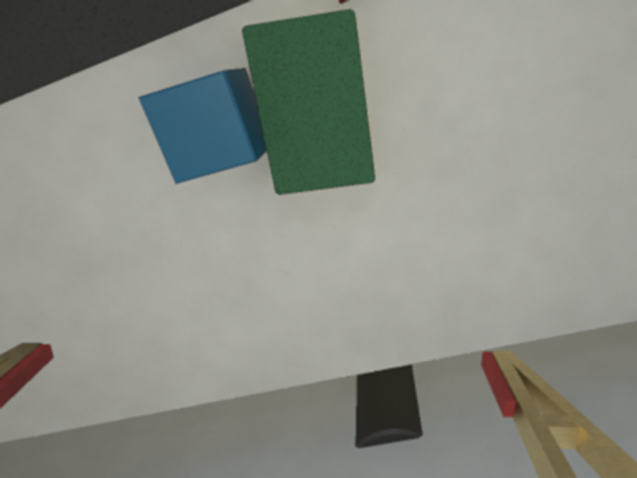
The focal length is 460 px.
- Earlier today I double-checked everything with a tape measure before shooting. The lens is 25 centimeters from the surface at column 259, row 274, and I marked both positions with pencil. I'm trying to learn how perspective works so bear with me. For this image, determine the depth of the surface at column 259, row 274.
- 25 centimeters
